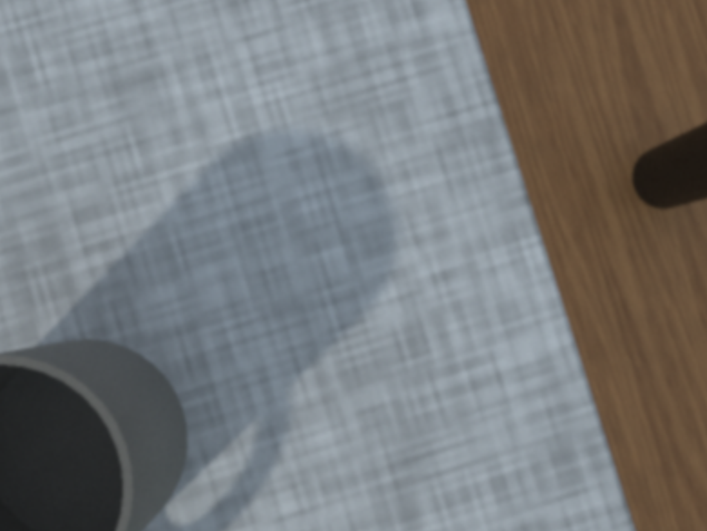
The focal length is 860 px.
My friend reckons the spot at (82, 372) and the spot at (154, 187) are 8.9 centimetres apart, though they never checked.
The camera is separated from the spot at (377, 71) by 37.4 centimetres.
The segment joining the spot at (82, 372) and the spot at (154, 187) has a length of 10.6 centimetres.
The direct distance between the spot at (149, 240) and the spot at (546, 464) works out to 19.6 centimetres.
